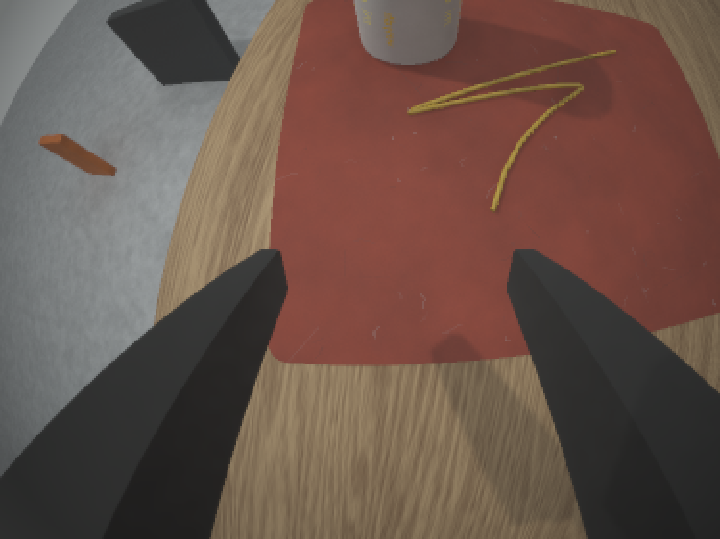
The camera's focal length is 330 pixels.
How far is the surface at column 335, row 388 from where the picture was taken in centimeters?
~16 centimetres
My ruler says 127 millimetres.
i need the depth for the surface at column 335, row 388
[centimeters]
12.7 centimetres
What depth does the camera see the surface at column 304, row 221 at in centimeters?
~13.8 centimetres
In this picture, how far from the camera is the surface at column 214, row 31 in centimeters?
~72.7 centimetres
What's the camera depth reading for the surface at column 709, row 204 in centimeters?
~10.6 centimetres
